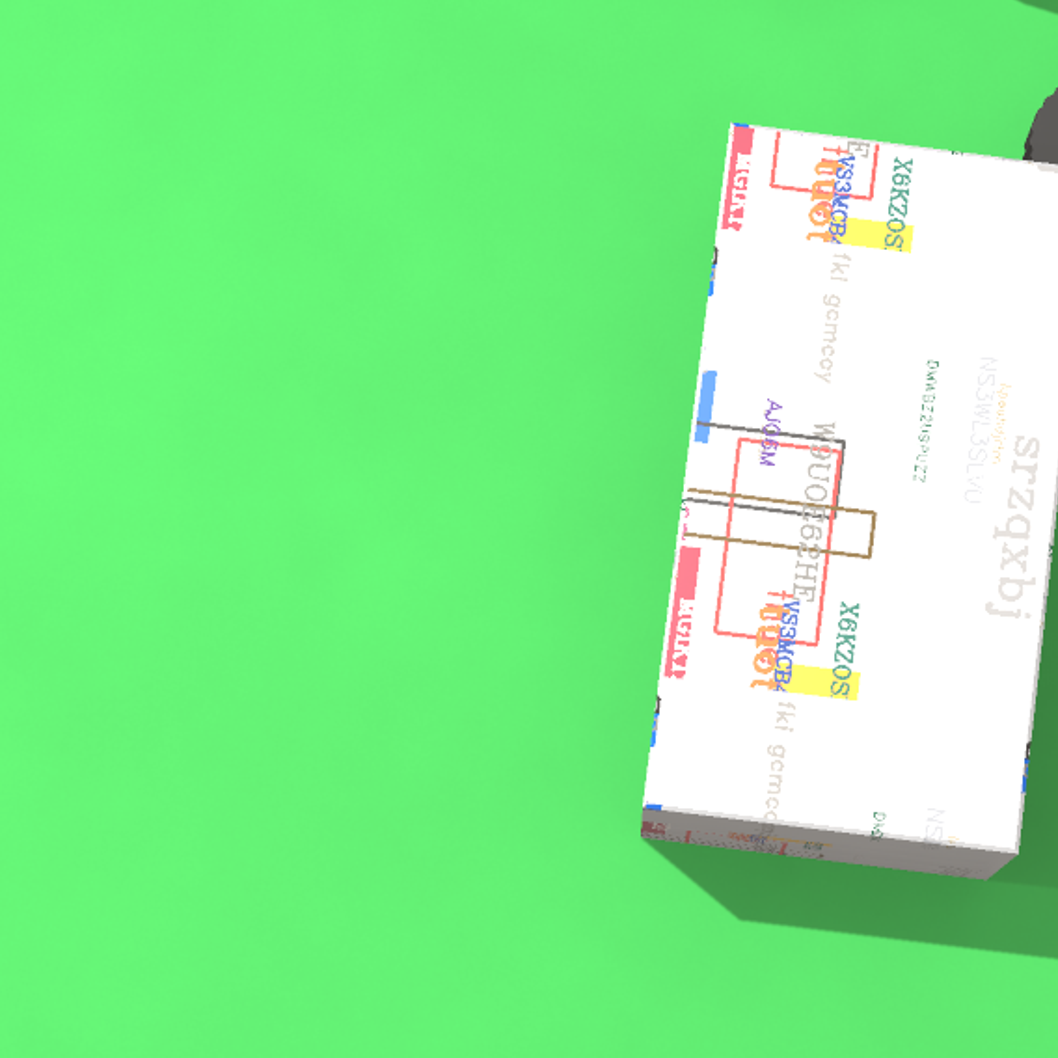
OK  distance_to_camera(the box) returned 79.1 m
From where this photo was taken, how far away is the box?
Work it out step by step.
79.1 m can't be right, so I'll go by the picture.
Physical size ≈ 13.3 cm
Endpoints: (826, 858), (916, 145)
Size in pixels = √((916 − 826)² + (858 − 145)²) = 719 px
Focal length ≈ 4320 px
Depth = focal length × physical size ÷ size in pixels = 4320 × 13.3 ÷ 719 = 79.9 cm
